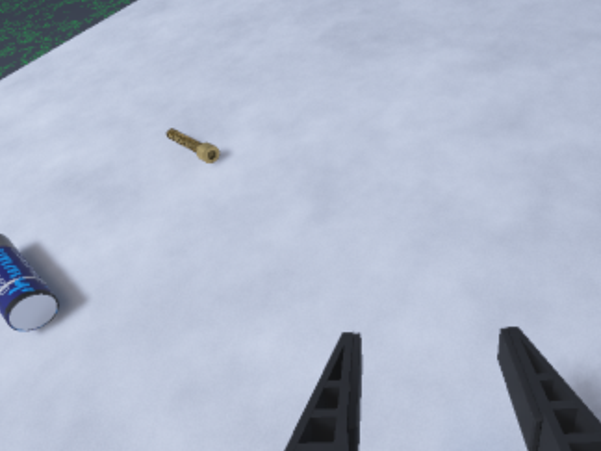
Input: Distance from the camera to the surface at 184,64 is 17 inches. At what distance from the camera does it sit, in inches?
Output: 17 inches
